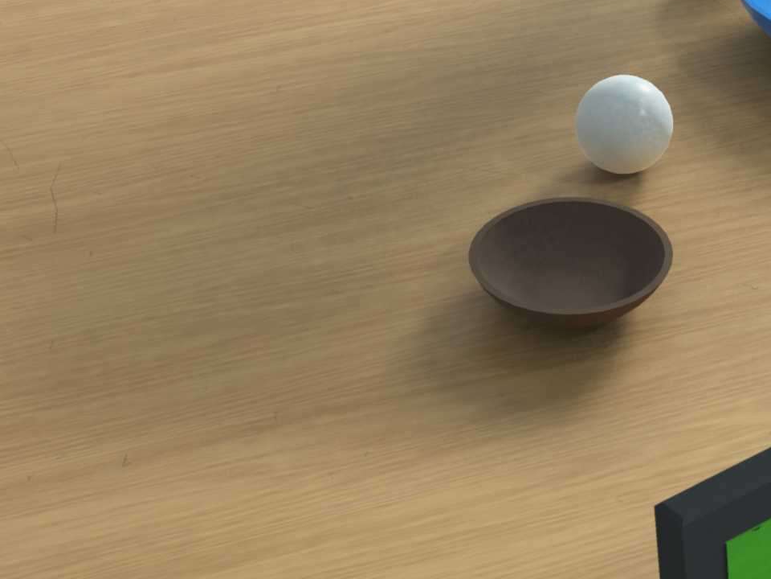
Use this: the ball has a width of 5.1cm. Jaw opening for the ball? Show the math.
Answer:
Physical span ≈ 5.1 cm (given)
No estimate is needed, so the answer is 5.1 cm.
